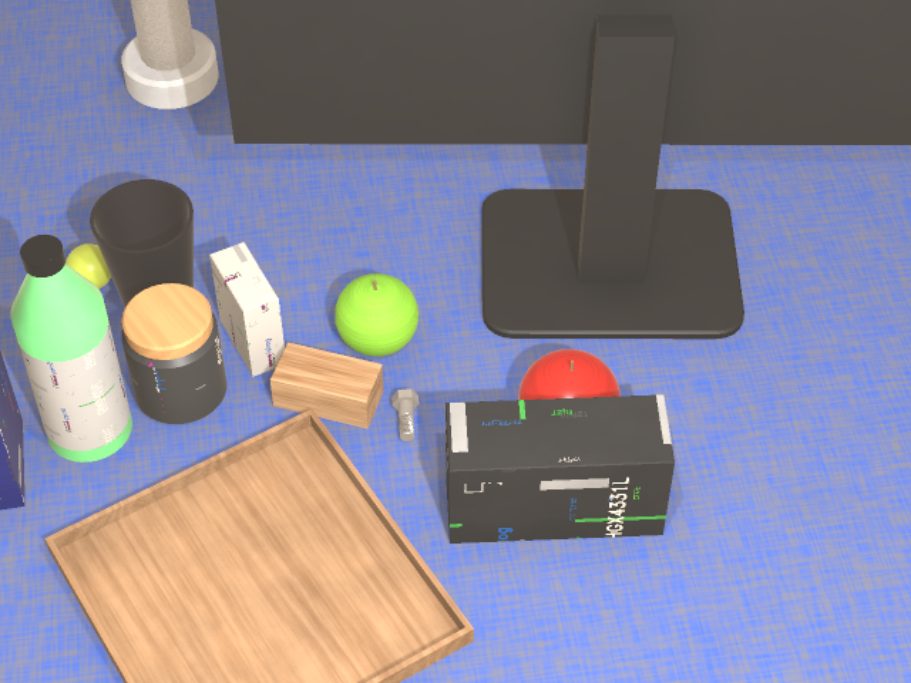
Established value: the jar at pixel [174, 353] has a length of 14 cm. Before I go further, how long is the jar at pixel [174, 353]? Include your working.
Physical span ≈ 14.0 cm (as stated)
There's nothing to calculate: the length is 14.0 cm.
